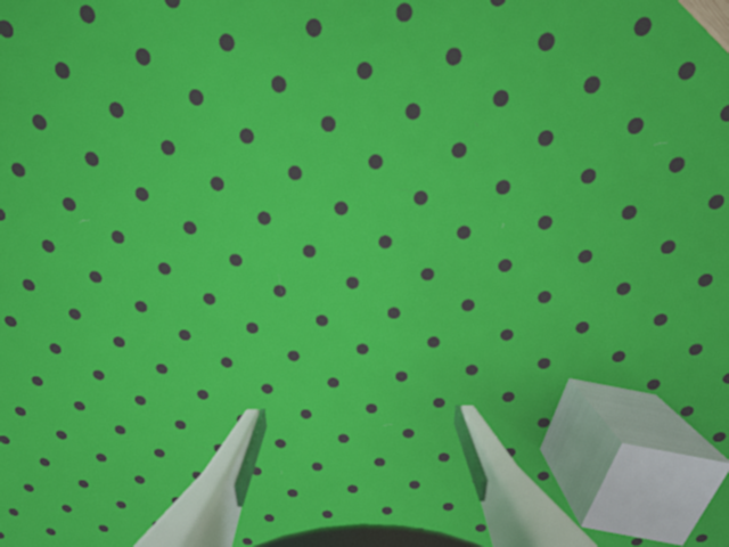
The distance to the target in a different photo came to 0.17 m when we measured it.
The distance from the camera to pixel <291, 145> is 0.176 m.
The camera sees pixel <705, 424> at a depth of 0.212 m.
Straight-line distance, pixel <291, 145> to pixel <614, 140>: 0.144 m.
